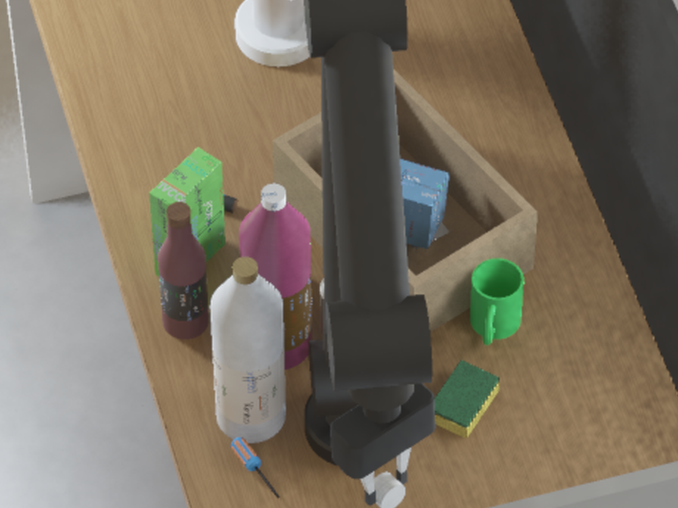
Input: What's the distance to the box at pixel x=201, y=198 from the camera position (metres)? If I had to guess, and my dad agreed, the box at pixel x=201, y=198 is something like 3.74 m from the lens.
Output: approx. 4.34 m
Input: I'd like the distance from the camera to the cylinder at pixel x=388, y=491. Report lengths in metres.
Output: approx. 3.77 m
